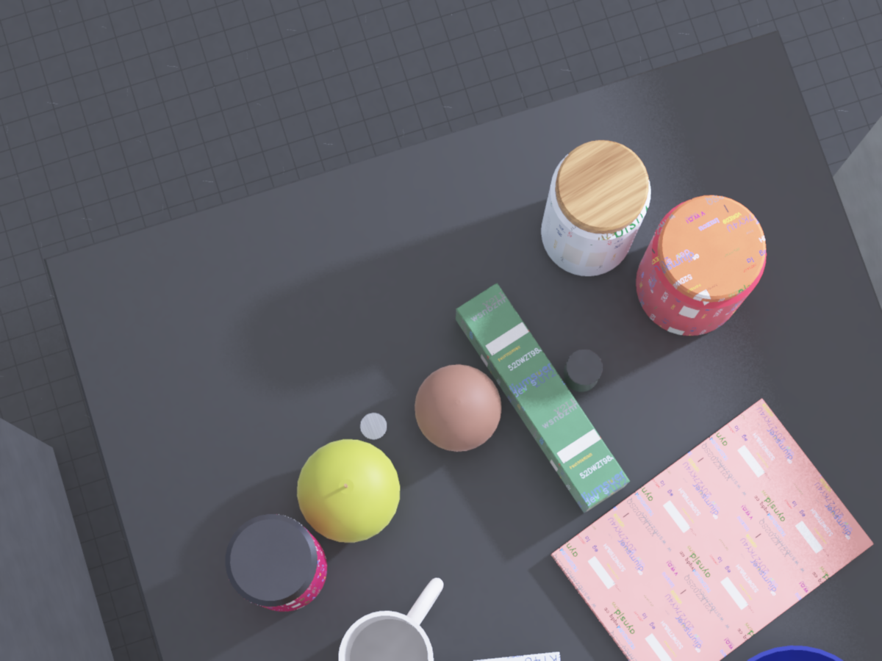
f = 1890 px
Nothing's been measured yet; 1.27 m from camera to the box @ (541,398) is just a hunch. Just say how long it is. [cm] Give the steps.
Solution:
Distance from the camera ~ 144.5 cm
Opposite edges: (474, 297), (607, 497)
Apparent span = sqrt((607 - 474)**2 + (497 - 297)**2) = 240 px
Physical span = distance from the camera * apparent span / focal length = 144.5 * 240 / 1890 = 18.3 cm
